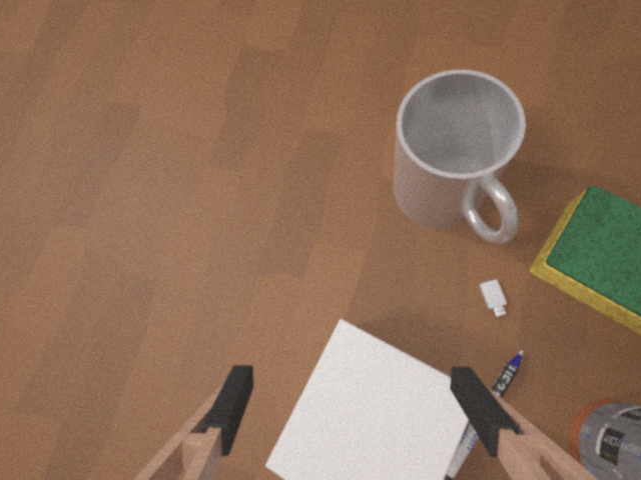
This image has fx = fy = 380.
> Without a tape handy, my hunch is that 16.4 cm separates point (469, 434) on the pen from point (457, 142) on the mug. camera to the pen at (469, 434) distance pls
27 cm
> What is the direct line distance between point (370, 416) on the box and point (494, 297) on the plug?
14.5 cm
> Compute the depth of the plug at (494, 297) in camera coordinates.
29.4 cm
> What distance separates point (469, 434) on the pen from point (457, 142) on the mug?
23.1 cm
